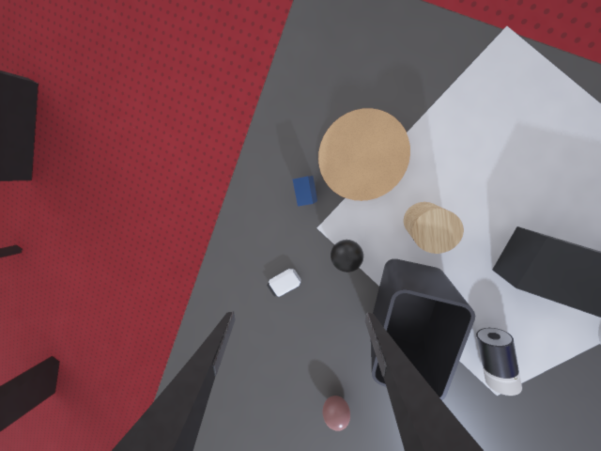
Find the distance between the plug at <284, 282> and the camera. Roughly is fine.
around 0.33 m
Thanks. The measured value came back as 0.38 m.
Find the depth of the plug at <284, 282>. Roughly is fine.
0.38 m
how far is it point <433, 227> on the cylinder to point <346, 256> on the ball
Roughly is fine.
around 0.11 m
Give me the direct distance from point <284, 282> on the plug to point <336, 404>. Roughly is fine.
around 0.22 m
